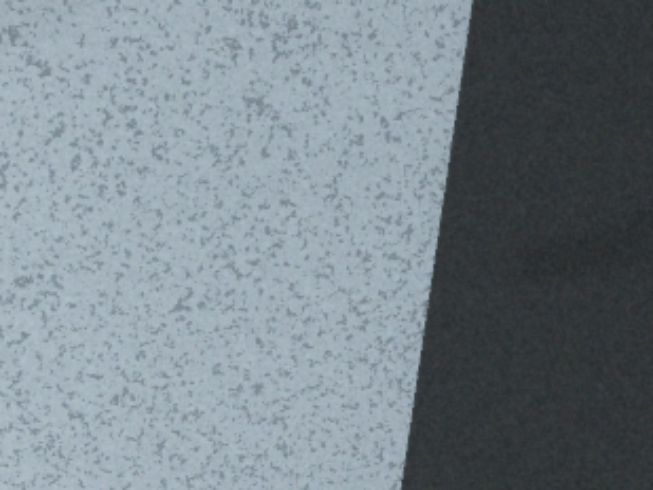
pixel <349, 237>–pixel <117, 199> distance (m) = 0.053
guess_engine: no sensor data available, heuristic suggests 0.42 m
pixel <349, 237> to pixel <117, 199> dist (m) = 0.053
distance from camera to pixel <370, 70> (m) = 0.157
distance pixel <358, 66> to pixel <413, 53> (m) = 0.012
